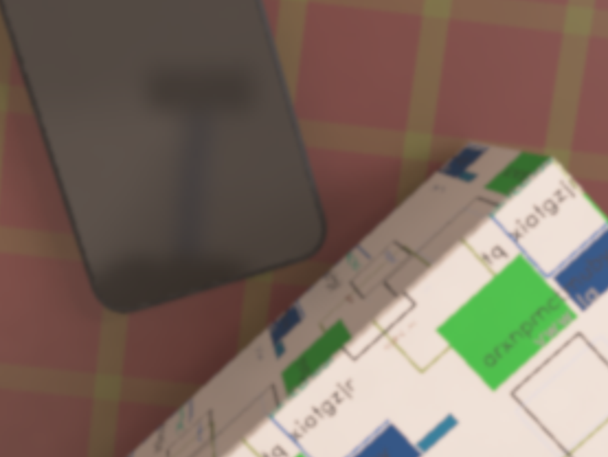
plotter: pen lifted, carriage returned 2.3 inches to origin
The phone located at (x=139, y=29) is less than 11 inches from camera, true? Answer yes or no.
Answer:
yes
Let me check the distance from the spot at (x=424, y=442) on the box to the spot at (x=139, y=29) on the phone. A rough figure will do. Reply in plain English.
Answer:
It's about 5 inches.
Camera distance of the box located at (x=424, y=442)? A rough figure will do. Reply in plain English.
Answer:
Estimated at 8 inches.
